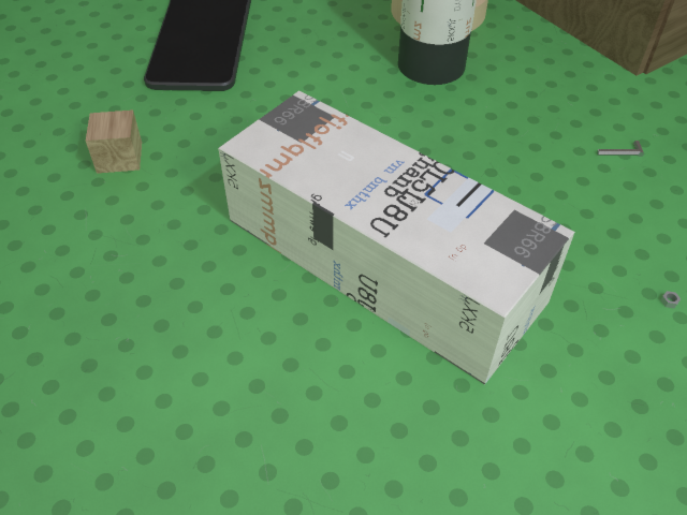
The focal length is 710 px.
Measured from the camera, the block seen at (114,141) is 20 inches away.
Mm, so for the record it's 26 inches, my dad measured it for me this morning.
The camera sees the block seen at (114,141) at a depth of 26 inches.
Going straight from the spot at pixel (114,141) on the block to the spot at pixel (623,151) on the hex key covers 19 inches.
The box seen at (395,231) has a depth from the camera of 20 inches.
